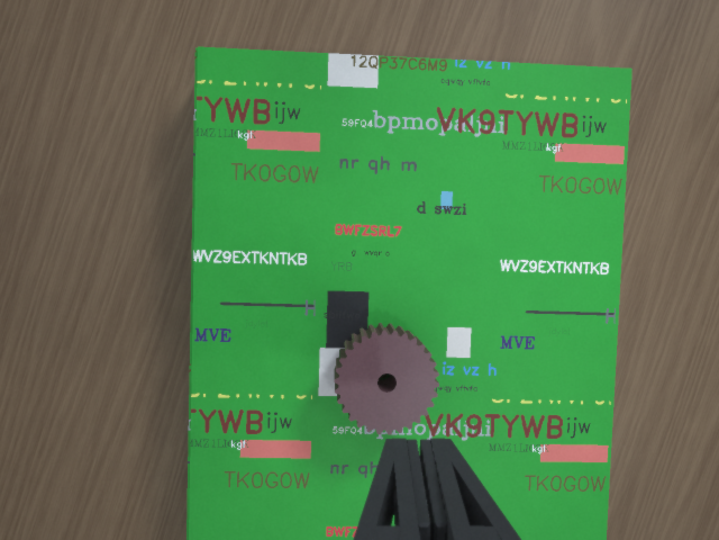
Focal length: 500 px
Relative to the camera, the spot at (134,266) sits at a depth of 18 centimetres.
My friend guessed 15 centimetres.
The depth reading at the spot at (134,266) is 18 centimetres.
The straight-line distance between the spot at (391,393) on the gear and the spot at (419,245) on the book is 5 centimetres.
